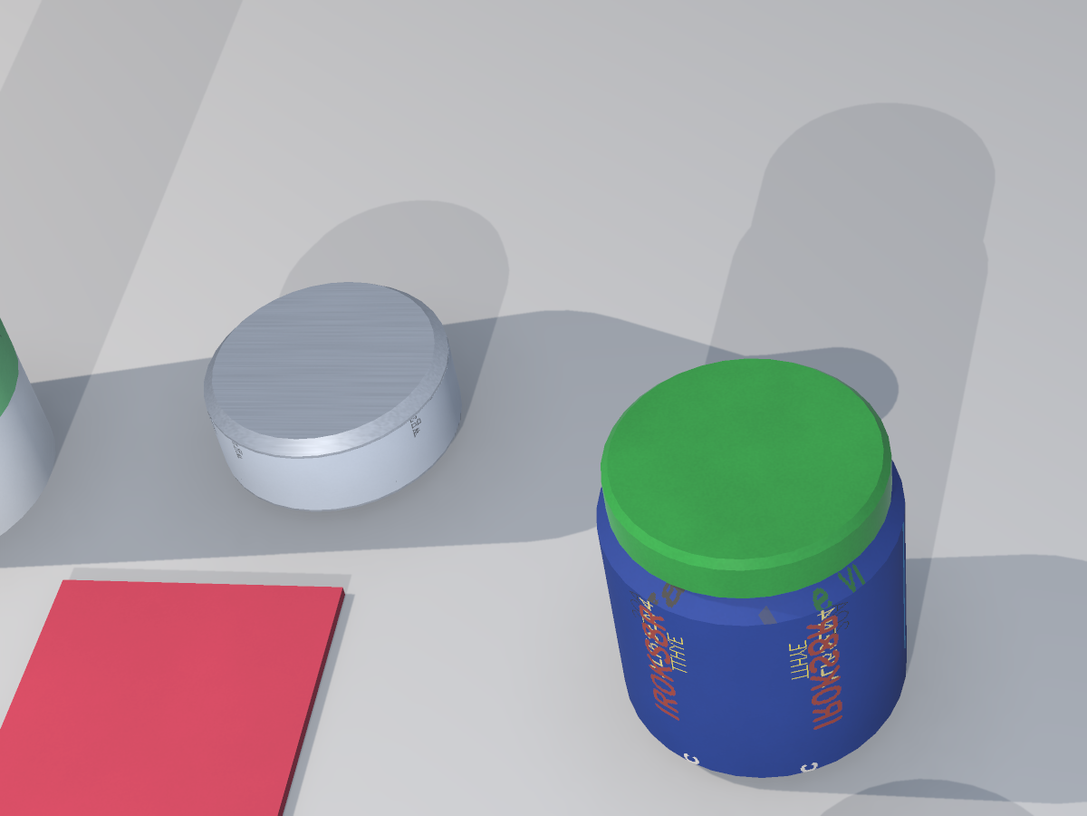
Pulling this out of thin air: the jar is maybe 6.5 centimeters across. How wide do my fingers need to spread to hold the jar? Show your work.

Depth ≈ 50.4 cm
Edge pixels: (605, 573), (905, 562)
Size in the image = sqrt((905 - 605)^2 + (573 - 562)^2) = 300 px
Focal length ≈ 1880 px
True size = depth * size in the image / focal length = 50.4 * 300 / 1880 = 8.0 cm
